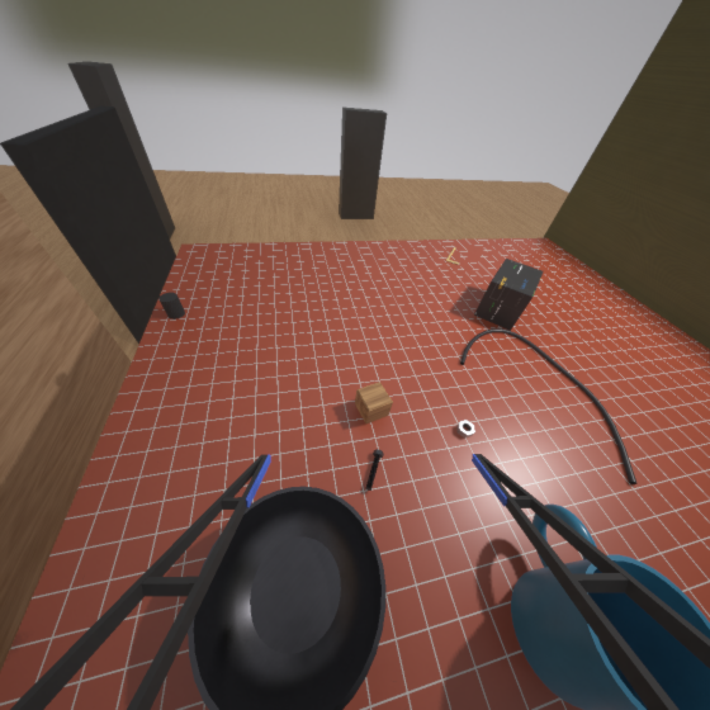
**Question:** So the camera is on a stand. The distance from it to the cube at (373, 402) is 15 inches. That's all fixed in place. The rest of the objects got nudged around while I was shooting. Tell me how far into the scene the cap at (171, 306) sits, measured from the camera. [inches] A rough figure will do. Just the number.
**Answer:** 19

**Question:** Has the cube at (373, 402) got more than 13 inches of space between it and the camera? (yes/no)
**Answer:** Yes

